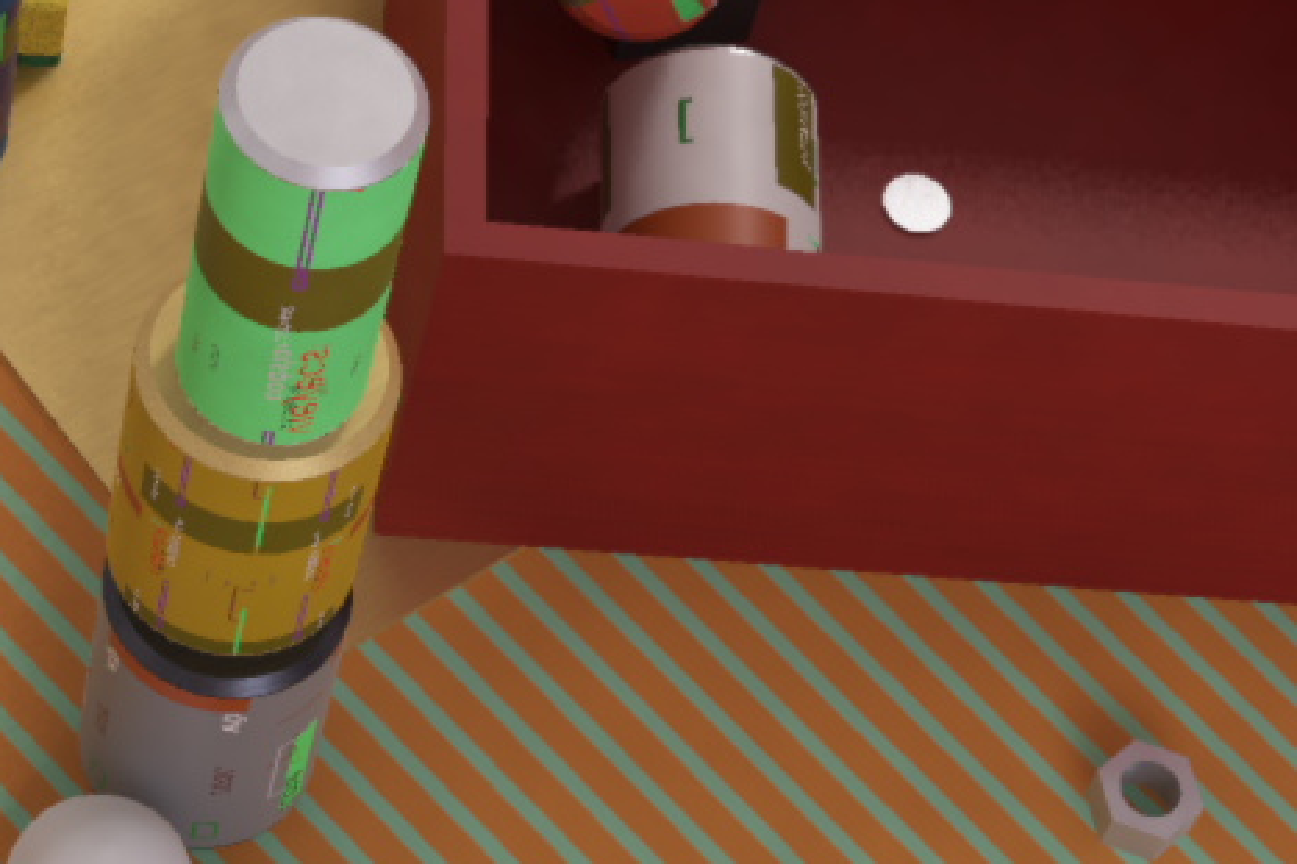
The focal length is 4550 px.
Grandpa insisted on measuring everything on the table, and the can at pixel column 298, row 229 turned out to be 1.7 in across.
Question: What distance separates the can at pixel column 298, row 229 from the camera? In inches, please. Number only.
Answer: 37.6

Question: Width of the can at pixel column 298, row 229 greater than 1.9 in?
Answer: No

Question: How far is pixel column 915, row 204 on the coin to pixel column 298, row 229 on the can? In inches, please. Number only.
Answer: 15.7

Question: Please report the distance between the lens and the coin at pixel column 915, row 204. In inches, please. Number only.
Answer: 52.4

